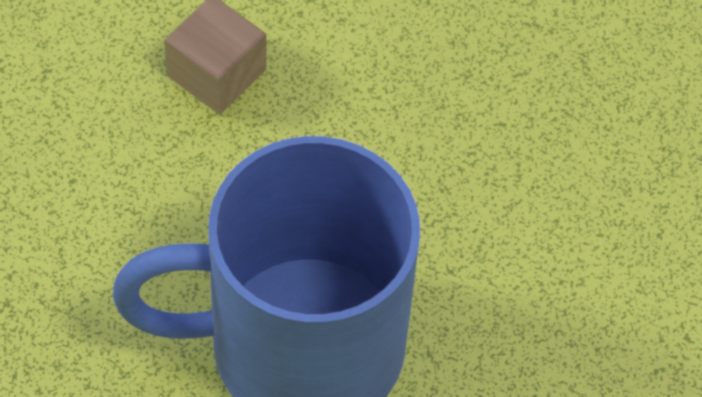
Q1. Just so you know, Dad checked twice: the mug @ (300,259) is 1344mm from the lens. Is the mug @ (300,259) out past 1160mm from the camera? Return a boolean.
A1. True

